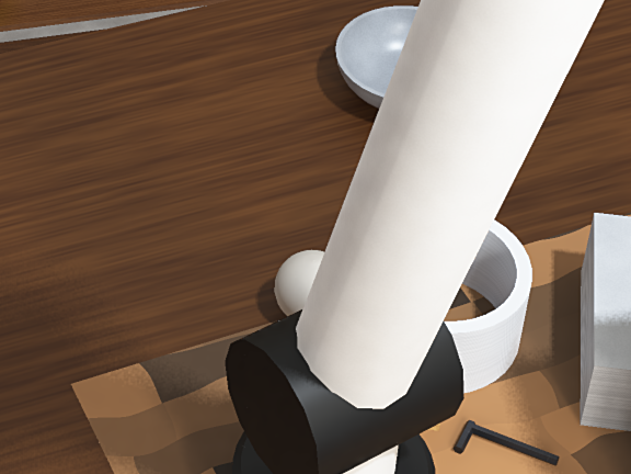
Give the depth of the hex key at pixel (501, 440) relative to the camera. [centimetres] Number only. 99.8
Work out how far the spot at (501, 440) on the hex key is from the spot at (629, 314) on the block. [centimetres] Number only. 9.1
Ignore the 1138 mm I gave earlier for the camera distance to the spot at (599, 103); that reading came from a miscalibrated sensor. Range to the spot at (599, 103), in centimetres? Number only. 118.9
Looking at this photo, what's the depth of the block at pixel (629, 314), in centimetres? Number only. 100.6
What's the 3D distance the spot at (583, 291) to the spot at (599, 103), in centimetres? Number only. 16.6
